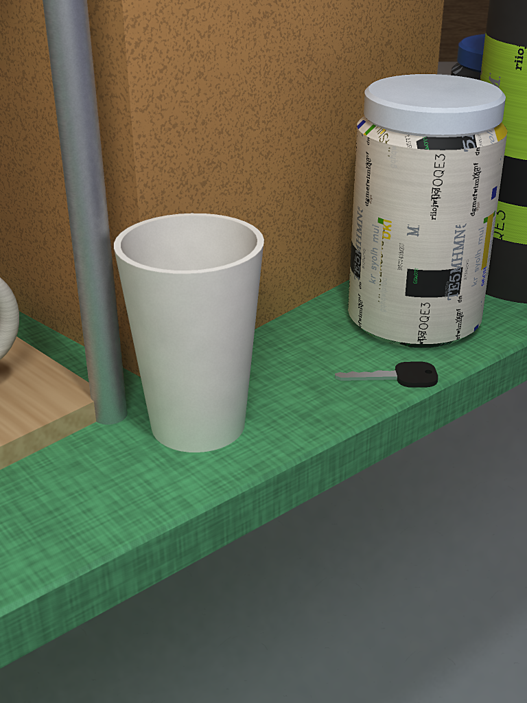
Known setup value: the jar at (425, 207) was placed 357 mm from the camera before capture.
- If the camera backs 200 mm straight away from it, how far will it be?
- 557 mm
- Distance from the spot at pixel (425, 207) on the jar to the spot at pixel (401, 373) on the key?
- 68 mm
